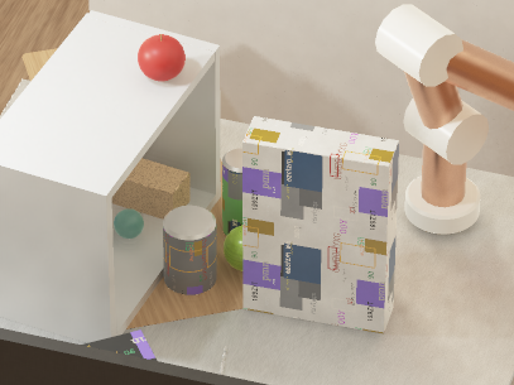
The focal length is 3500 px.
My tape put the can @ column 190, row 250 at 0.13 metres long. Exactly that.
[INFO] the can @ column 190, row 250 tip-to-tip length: 0.13 metres.
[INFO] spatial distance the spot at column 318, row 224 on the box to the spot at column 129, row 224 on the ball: 0.34 metres.
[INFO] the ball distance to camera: 5.14 metres.
